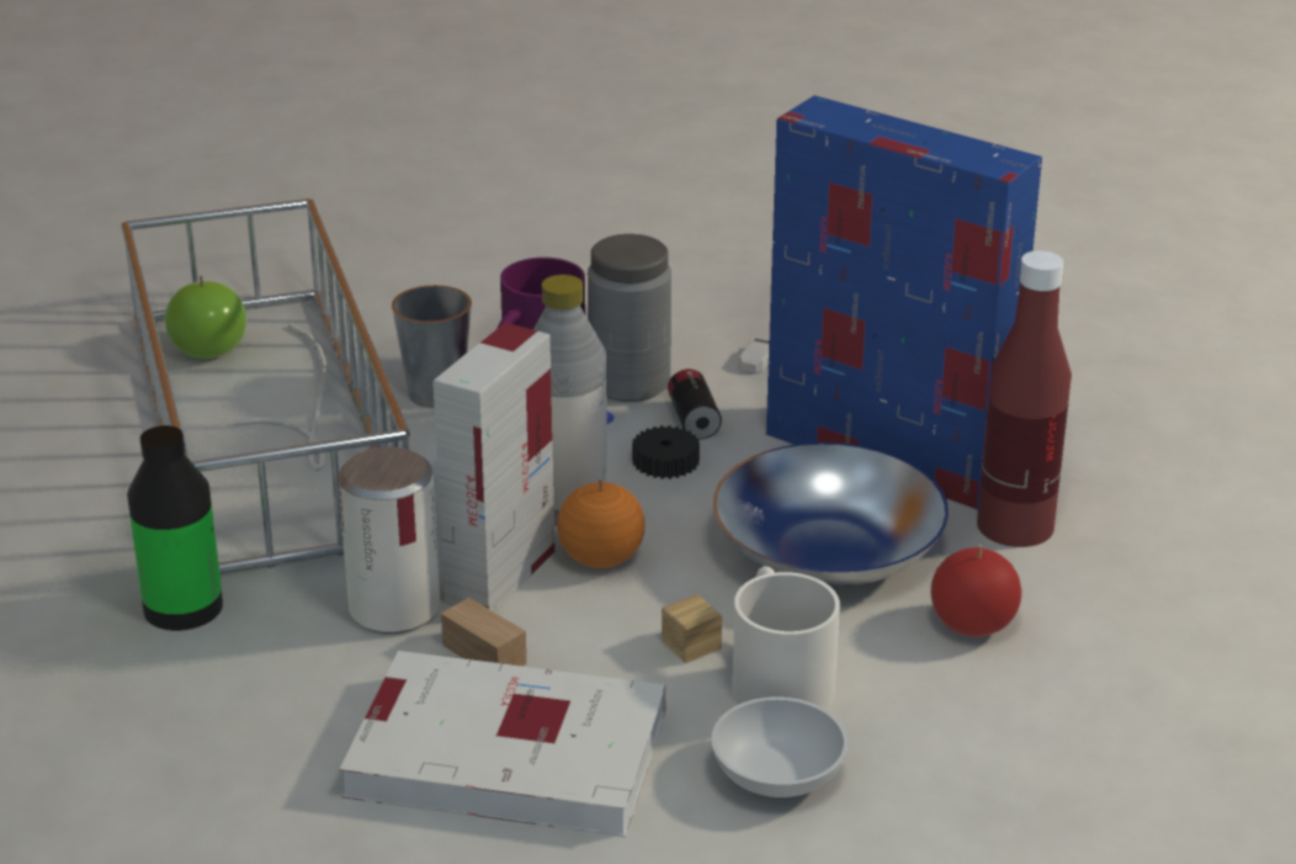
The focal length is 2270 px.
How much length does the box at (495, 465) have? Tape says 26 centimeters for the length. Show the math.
True span ≈ 26.0 cm (given)
There's nothing to calculate: the length is 26.0 cm.
